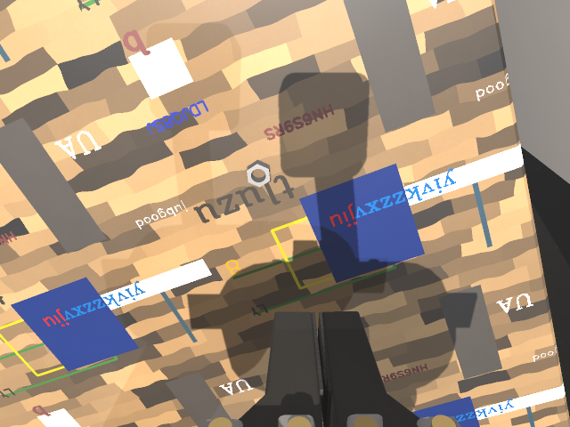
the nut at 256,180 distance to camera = 208 mm
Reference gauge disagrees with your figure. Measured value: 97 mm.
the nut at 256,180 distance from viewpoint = 97 mm
